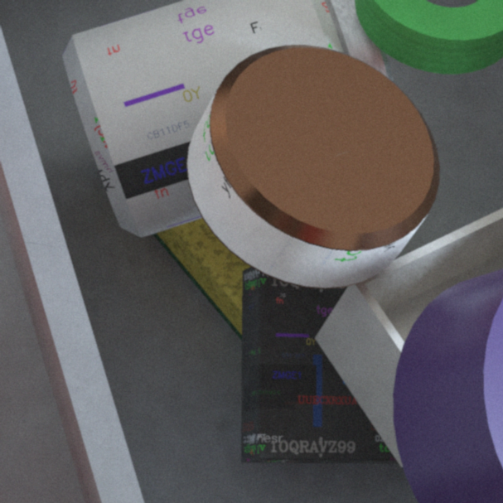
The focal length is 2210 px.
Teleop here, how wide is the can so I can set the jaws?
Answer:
8.3 cm
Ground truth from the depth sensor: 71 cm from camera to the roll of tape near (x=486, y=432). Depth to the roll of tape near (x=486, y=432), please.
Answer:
71 cm
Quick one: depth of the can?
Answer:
75.1 cm
